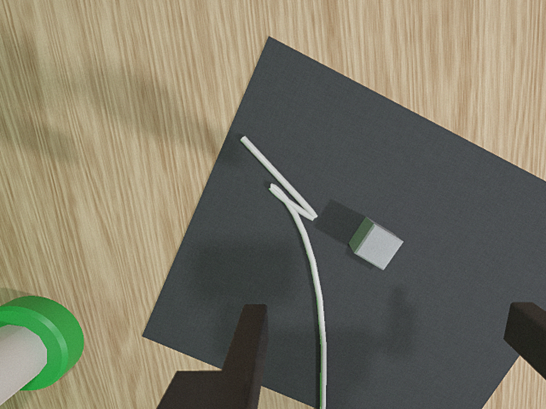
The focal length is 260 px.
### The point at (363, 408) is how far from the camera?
268 mm

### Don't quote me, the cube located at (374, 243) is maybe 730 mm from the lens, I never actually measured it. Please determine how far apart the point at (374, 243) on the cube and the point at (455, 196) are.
93 mm

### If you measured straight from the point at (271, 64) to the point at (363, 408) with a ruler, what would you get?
352 mm

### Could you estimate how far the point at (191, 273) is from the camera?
262 mm

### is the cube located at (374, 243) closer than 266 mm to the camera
Yes

